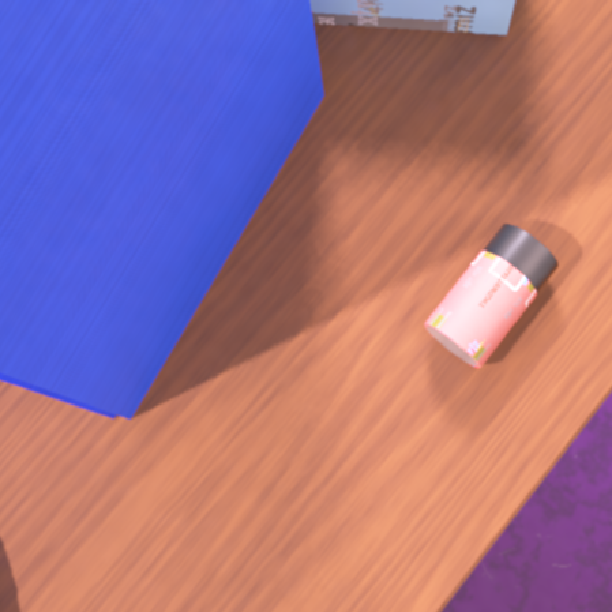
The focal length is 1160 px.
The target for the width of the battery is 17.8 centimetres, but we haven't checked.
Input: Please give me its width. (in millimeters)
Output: Just about 32 millimetres.
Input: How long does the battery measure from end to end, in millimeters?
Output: 64 millimetres end to end.
